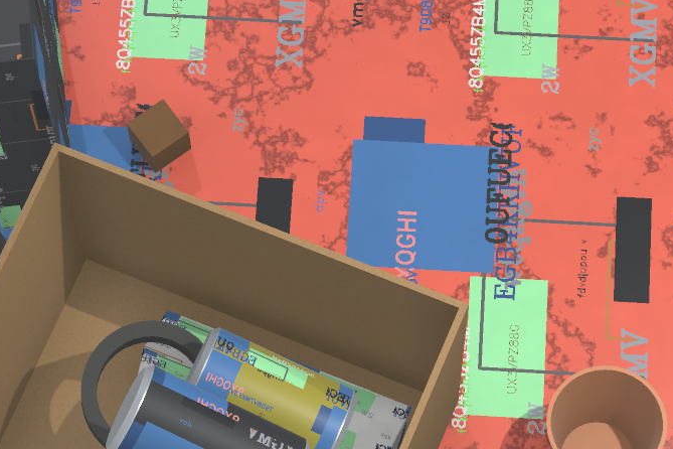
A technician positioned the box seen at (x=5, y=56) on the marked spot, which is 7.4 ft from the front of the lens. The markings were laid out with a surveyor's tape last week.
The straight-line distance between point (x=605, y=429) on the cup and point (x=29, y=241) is 1.7 ft.
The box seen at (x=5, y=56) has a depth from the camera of 7.4 ft.
